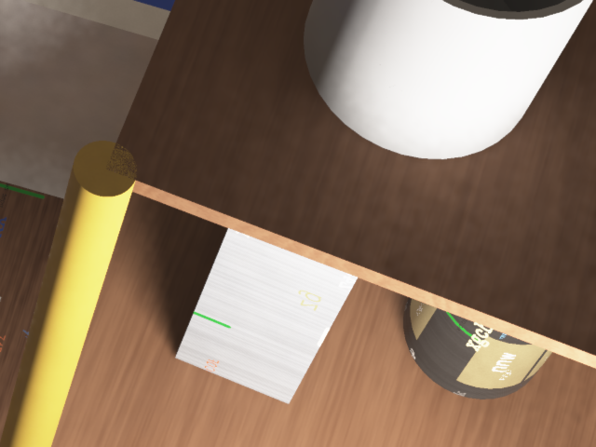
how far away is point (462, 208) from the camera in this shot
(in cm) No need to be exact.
77 cm from the camera.
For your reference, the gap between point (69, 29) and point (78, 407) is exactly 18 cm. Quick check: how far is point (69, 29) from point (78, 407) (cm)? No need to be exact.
18 cm, going by the figure you gave.
